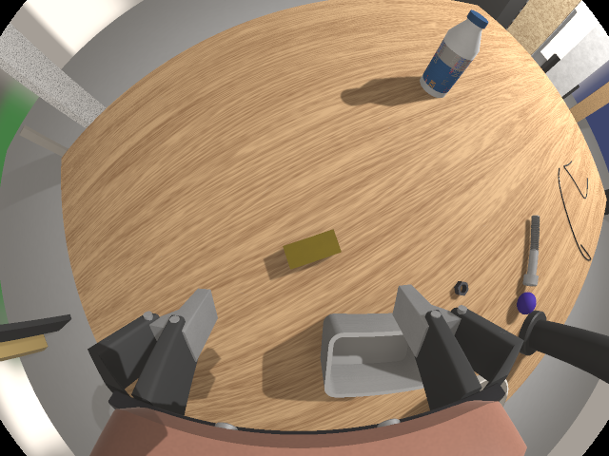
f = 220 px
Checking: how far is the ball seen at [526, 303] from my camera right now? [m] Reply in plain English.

I'd estimate 0.222 metres.

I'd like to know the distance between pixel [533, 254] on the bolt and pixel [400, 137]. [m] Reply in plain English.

About 0.32 metres apart.

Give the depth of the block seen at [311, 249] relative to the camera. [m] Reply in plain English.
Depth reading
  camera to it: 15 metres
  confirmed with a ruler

That 15 metres doesn't fit this picture. I'd estimate 0.245 metres.

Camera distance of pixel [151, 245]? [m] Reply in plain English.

Depth: 0.274 metres.

